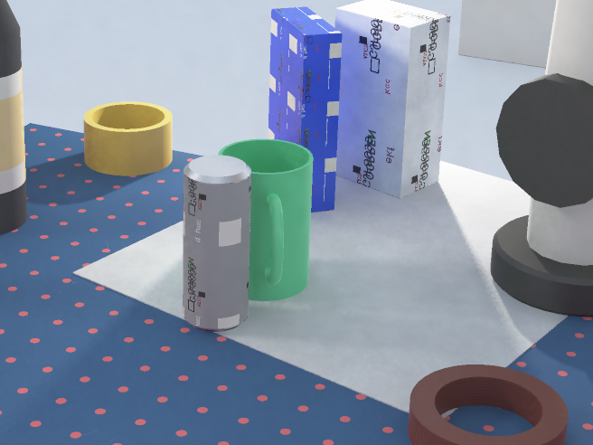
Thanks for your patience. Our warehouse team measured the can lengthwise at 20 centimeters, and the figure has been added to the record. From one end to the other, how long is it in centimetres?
20 cm

